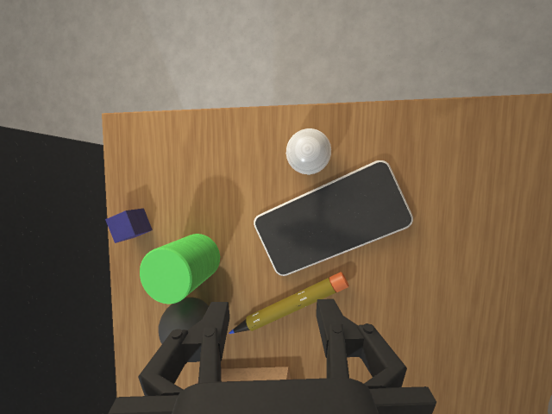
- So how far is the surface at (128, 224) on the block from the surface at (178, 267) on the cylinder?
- Looks like 9.5 cm.
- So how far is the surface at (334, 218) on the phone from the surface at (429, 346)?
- Somewhere around 16.4 cm.
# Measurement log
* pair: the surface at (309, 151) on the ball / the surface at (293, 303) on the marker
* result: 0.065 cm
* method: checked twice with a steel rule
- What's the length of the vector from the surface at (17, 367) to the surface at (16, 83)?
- 161.6 cm
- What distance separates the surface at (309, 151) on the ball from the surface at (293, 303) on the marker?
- Roughly 15.6 cm. The 0.065 cm figure must have the wrong number or unit.
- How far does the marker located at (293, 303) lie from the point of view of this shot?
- It's about 25.2 cm away.
